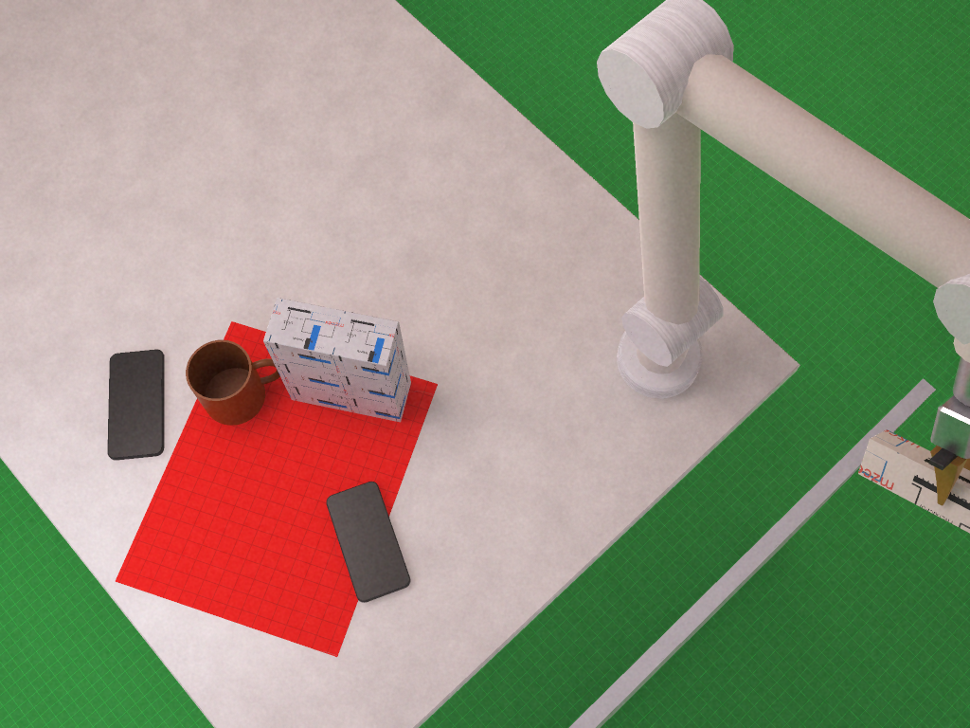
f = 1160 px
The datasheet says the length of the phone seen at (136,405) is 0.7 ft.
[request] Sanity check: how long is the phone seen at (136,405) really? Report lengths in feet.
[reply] 0.7
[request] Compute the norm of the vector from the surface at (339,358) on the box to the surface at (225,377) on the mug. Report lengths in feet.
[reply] 1.2
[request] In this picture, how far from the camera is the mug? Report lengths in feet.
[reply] 7.3
